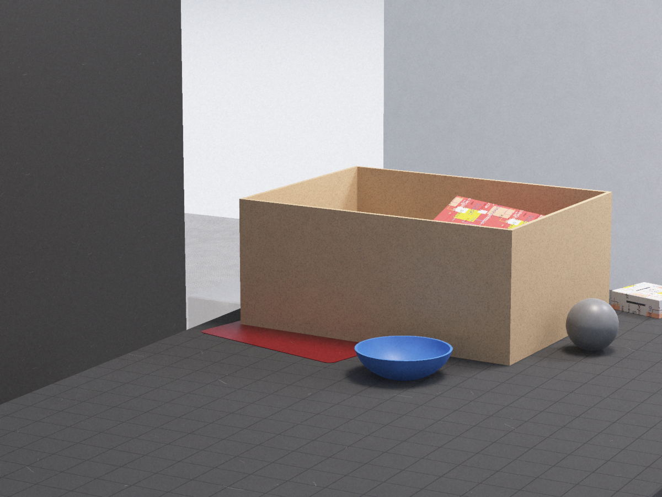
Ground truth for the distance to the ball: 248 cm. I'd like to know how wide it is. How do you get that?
Depth ~ 248.0 cm (given)
Edges: (566, 324), (618, 324)
Apparent size = 618 - 566 = 52 px
Focal length ~ 1990 px
Actual size = depth * apparent size / focal length = 248.0 * 52 / 1990 = 6.5 cm
